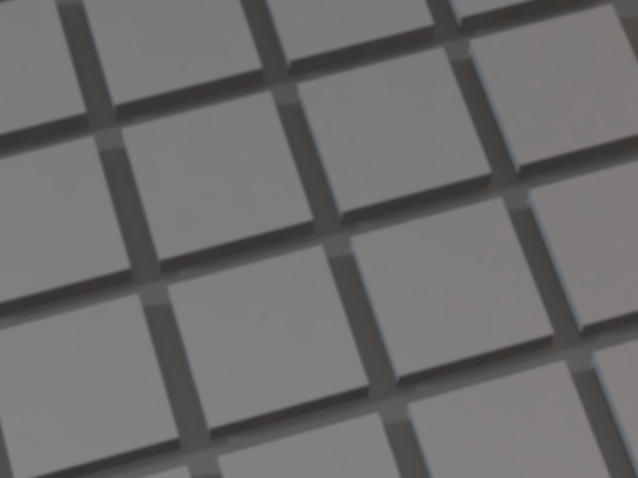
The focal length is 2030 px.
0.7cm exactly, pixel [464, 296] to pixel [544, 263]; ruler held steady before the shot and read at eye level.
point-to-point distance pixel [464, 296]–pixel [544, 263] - 0.7cm
